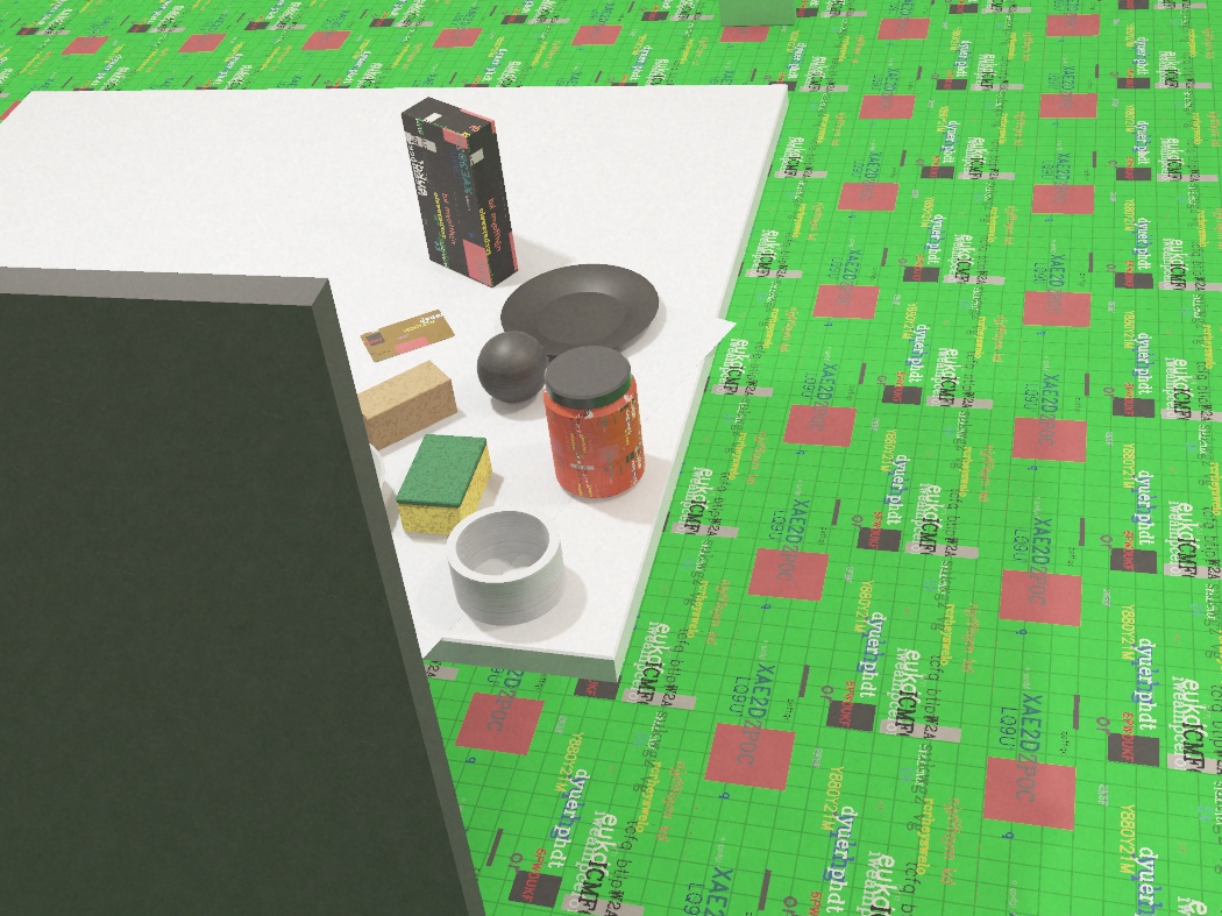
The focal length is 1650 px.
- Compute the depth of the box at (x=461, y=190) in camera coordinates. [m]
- Depth: 1.64 m.
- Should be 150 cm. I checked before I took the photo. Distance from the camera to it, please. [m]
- The stated value is 1.5 m.
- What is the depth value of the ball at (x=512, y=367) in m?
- The camera is 1.37 m from the ball at (x=512, y=367).
